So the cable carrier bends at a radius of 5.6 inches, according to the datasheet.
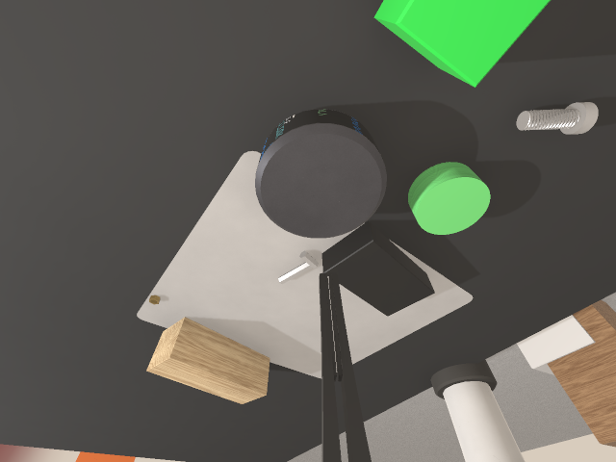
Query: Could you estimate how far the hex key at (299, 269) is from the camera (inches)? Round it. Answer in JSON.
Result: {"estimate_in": 11}
